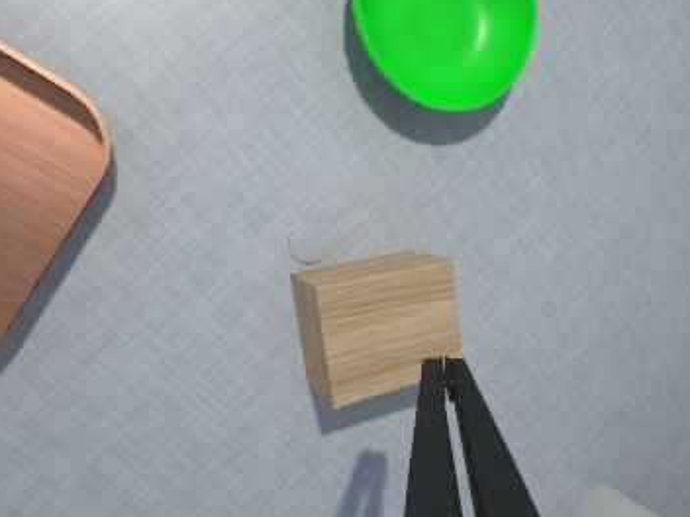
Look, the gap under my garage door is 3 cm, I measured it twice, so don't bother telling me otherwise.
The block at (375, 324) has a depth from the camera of 25.5 cm.
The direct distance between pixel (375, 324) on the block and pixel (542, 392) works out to 16.1 cm.
